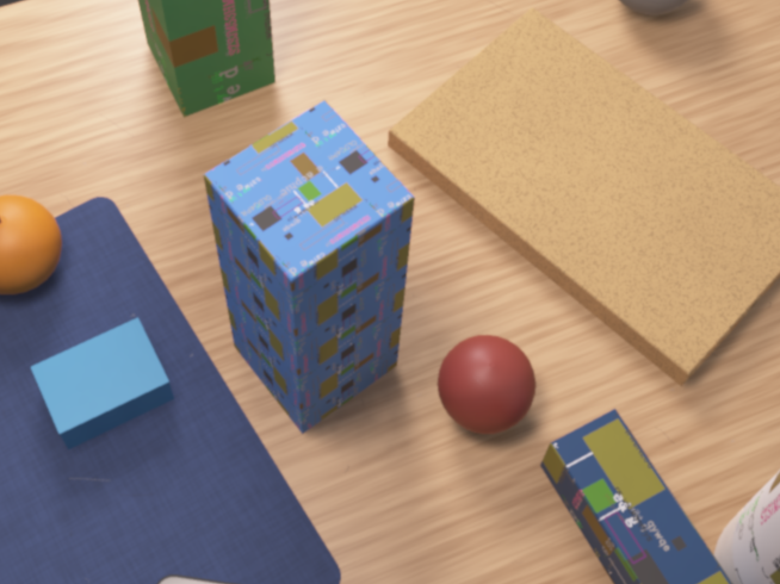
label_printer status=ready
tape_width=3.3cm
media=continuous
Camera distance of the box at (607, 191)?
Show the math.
Real span ≈ 24.5 cm
Opposite edges: (464, 65), (754, 304)
Apparent span = sqrt((754 - 464)^2 + (304 - 65)^2) = 376 px
Focal length ≈ 1230 px
Depth = focal length * real span / apparent span = 1230 * 24.5 / 376 = 80.1 cm
